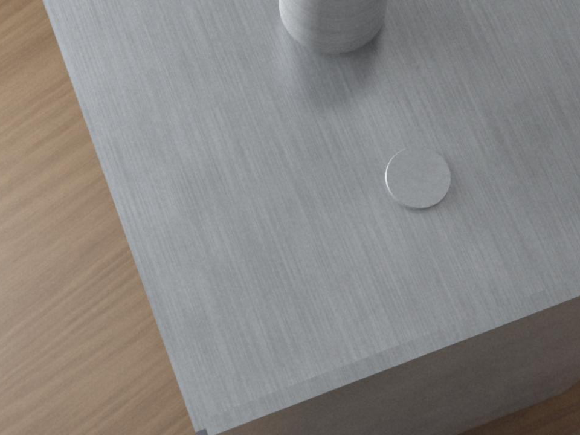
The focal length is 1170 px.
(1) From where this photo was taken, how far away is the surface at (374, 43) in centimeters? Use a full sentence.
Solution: Relative to the camera, the surface at (374, 43) sits at a depth of 41.1 cm.
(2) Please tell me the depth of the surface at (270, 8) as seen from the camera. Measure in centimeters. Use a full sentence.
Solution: Relative to the camera, the surface at (270, 8) sits at a depth of 41.5 cm.
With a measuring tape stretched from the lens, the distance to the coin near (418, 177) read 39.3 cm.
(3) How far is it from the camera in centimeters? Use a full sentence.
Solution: Measured from the camera, the coin near (418, 177) is 39.3 cm away.
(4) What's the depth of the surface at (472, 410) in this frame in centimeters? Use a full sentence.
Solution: The range from the camera to the surface at (472, 410) is 61.8 cm.
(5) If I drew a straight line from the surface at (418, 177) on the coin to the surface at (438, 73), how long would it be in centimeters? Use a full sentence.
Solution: Taking depth into account, the surface at (418, 177) on the coin and the surface at (438, 73) are 4.1 cm apart.
